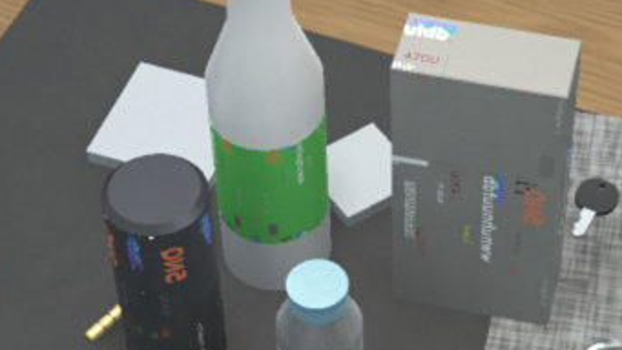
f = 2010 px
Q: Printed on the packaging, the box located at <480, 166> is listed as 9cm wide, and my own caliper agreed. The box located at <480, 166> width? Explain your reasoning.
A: Physical size: about 9.0 cm (from the question)
So the width is 9.0 cm.
